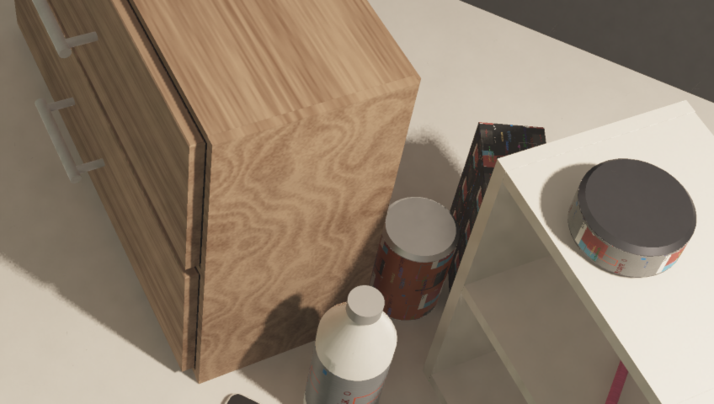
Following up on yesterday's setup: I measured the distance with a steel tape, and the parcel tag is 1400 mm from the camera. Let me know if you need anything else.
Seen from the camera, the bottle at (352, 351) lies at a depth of 992 mm.
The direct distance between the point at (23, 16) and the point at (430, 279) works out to 525 mm.
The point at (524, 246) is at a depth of 1005 mm.
